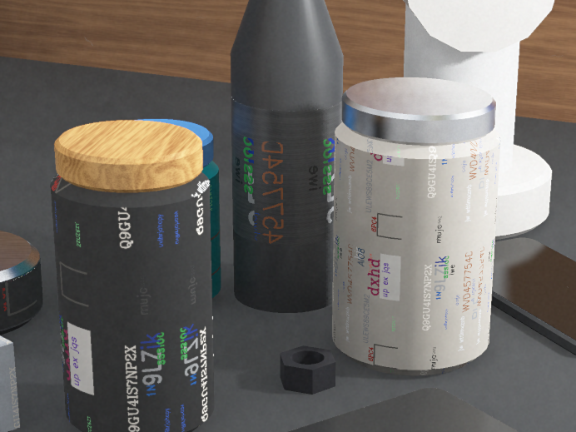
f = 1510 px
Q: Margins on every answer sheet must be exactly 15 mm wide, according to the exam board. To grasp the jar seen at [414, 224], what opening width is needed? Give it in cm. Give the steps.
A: Depth ~ 76.1 cm
Endpoints: (333, 224), (494, 228)
Size in the image = sqrt((494 - 333)**2 + (228 - 224)**2) = 161 px
Actual size = depth * size in the image / focal length = 76.1 * 161 / 1510 = 8.1 cm
